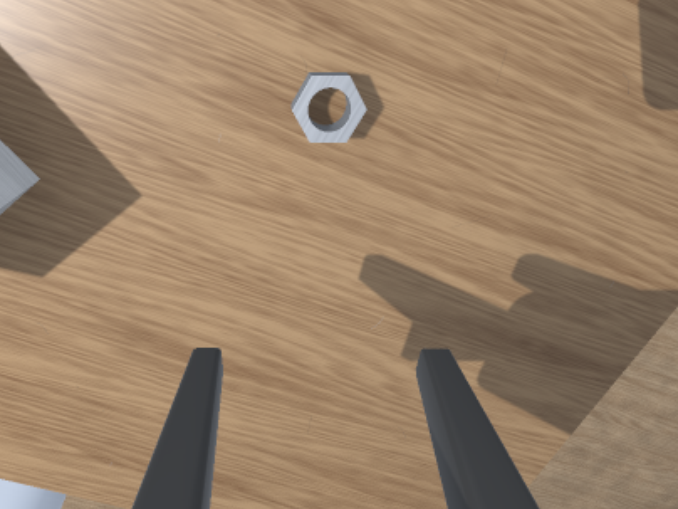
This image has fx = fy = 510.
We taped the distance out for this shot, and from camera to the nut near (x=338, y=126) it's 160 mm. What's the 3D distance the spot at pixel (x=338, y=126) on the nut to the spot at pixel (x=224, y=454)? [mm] 150
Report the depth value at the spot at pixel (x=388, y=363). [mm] 210
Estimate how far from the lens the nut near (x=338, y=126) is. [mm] 160
